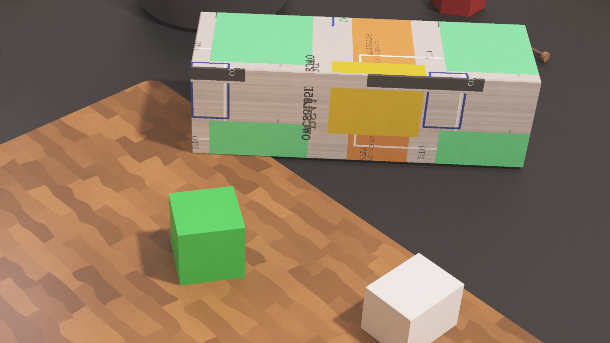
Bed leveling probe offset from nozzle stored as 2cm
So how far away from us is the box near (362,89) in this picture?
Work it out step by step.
Physical size ≈ 9.3 cm
Edges: (362, 159), (368, 18)
Apparent size = √((368 - 362)² + (159 - 18)²) = 141 px
Focal length ≈ 1060 px
Distance from the camera = focal length × physical size / apparent size = 1060 × 9.3 / 141 = 69.9 cm
